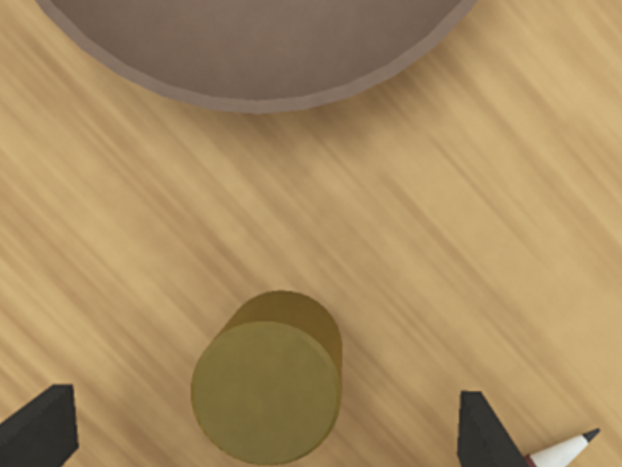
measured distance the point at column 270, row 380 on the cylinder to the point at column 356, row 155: 3 in.
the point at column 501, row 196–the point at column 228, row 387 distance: 4 in.
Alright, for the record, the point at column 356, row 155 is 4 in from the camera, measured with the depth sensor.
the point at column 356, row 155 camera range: 4 in.
